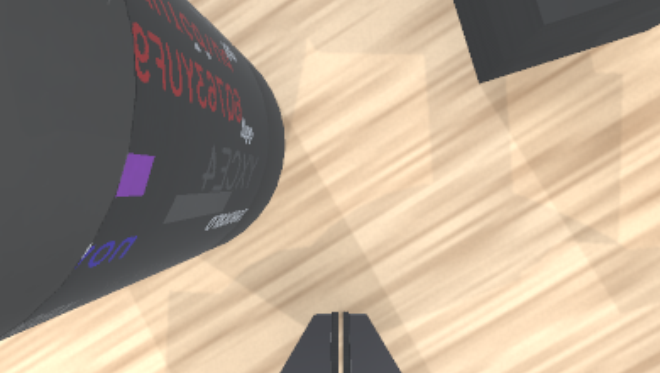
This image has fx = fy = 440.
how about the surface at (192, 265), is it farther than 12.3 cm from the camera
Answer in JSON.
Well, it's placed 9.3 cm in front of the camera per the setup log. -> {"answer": false}
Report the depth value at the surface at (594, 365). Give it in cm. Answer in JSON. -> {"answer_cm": 8.5}
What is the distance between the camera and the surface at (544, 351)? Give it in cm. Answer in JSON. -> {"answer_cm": 8.6}
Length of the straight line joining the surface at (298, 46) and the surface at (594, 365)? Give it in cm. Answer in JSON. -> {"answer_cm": 8.6}
